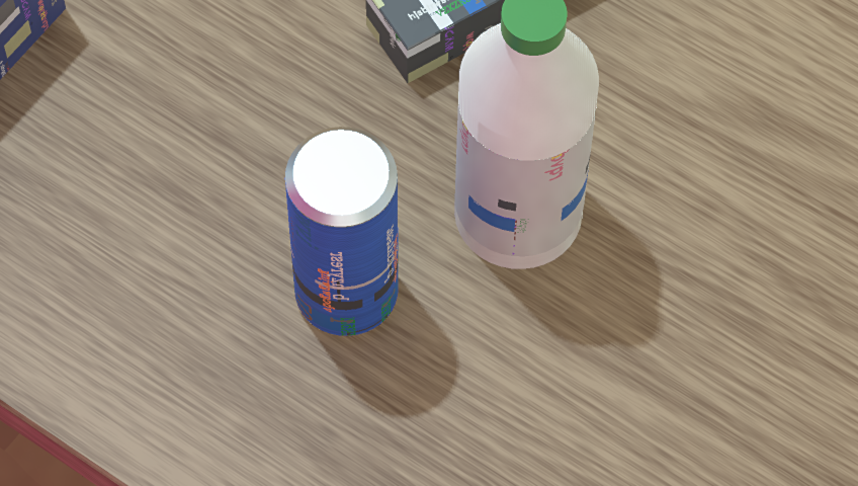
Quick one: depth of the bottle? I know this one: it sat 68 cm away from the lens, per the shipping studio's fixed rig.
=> 68 cm
